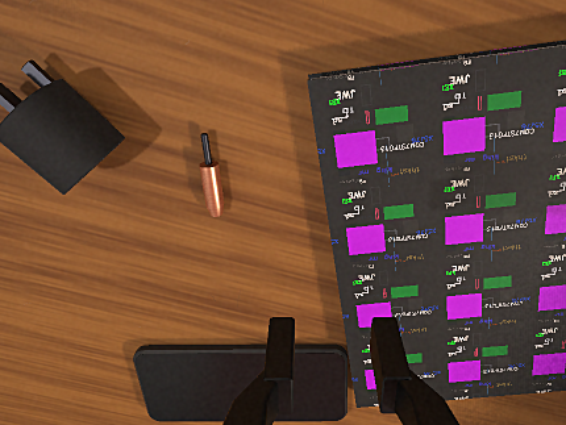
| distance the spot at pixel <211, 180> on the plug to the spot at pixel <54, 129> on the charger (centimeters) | 8 |
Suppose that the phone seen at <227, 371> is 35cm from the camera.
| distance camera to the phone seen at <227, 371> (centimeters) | 35 |
